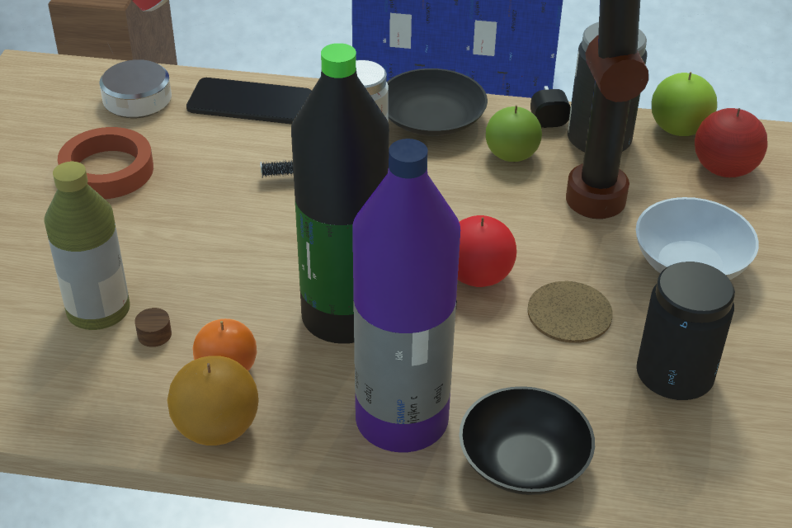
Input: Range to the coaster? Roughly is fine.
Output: around 125 cm
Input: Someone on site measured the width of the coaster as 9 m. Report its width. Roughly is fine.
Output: 9 m can't be right. It looks like about 9 cm.
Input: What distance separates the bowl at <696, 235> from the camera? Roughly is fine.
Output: around 133 cm
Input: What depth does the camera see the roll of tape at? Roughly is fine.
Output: around 144 cm
